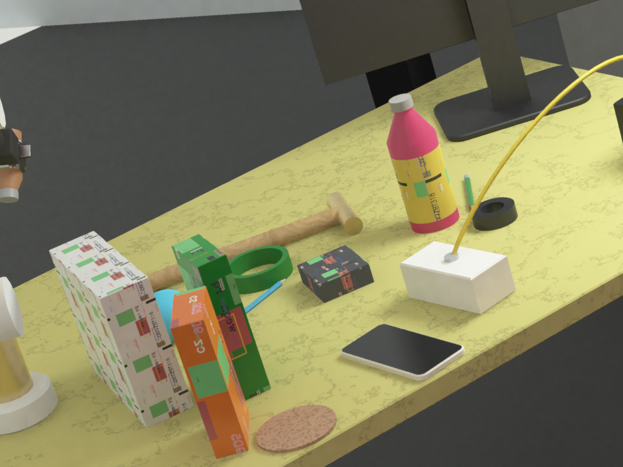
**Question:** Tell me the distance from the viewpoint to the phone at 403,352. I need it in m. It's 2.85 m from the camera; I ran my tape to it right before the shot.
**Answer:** 2.85 m.

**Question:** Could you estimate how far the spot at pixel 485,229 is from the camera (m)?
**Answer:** 3.18 m.

